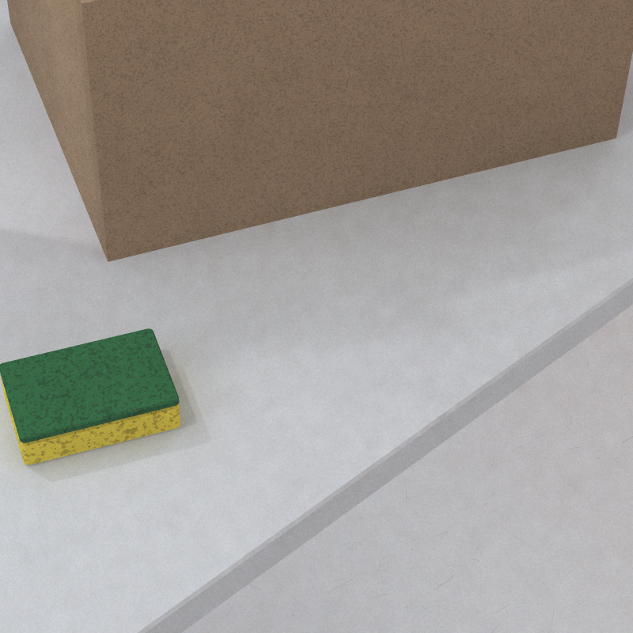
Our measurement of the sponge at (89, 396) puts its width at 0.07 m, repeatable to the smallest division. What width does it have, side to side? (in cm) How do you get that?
True size = 7.0 cm (from the question)
So the width is 7.0 cm.
